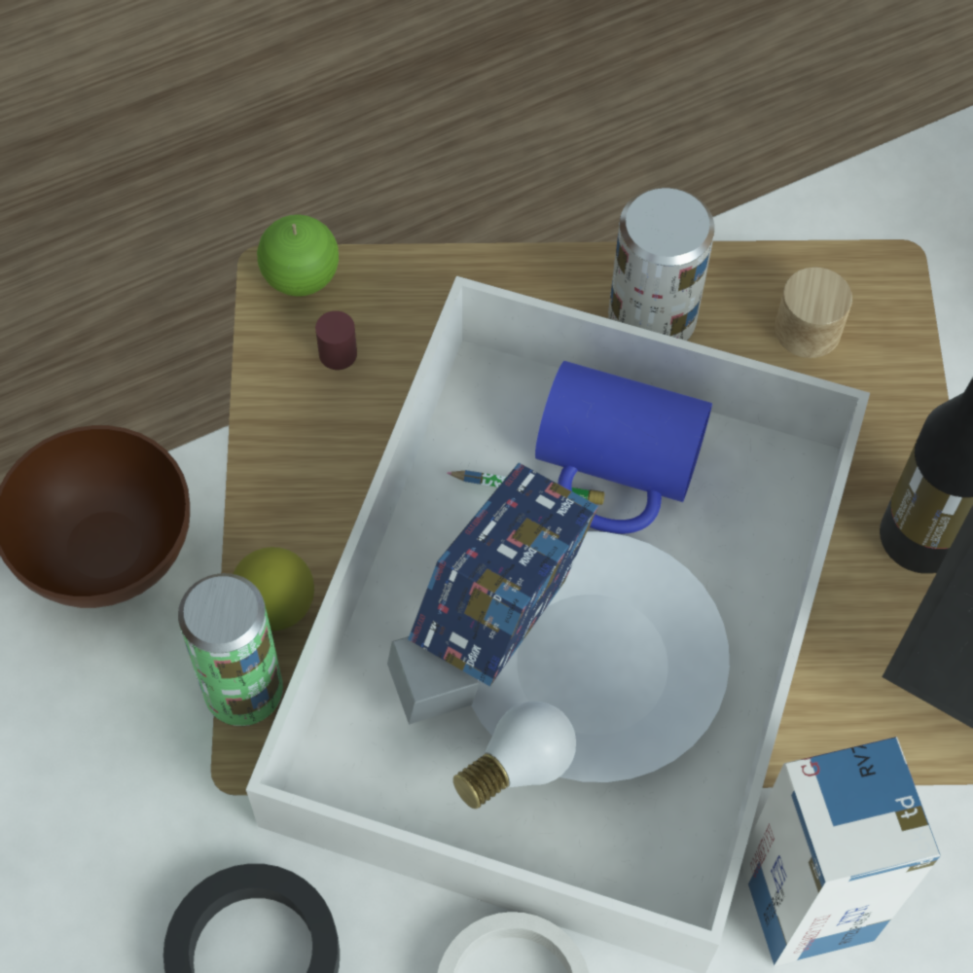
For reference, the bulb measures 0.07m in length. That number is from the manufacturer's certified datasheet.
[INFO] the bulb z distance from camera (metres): 0.972
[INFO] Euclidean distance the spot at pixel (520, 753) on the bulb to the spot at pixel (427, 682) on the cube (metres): 0.063
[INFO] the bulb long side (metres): 0.07
